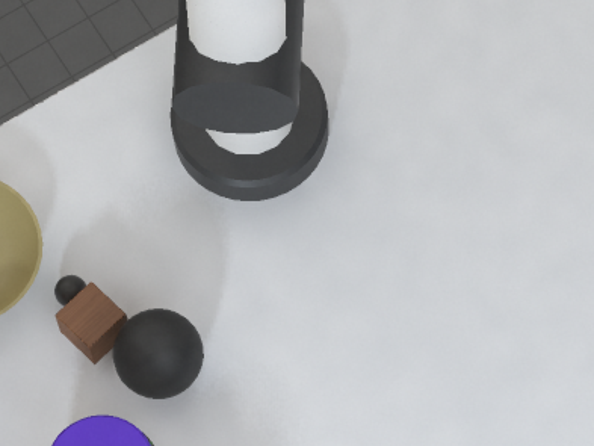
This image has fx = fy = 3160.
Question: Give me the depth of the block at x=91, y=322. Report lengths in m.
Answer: The depth is 2.34 m.

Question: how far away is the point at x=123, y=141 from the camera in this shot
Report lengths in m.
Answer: Roughly 2.43 m from the viewpoint.

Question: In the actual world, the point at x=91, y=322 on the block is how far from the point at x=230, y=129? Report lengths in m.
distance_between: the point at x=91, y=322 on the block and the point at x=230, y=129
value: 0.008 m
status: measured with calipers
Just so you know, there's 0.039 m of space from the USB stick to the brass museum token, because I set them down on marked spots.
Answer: About 0.18 m, going by the photo. Is 0.008 m a typo?

